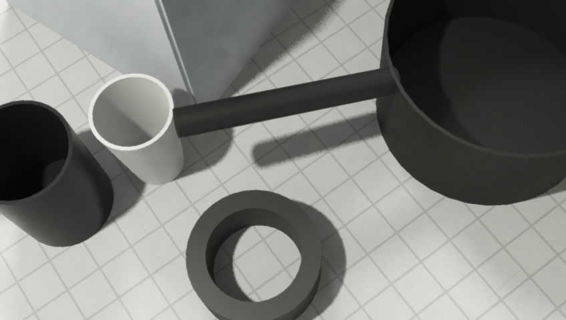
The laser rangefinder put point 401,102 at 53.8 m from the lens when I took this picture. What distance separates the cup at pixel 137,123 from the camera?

The depth is 61.3 cm.

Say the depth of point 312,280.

Its depth is about 54.3 cm.

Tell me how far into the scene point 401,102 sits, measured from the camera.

That 53.8 m doesn't fit this picture. I'd estimate 53.8 cm.

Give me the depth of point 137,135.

It's 62.6 cm away.

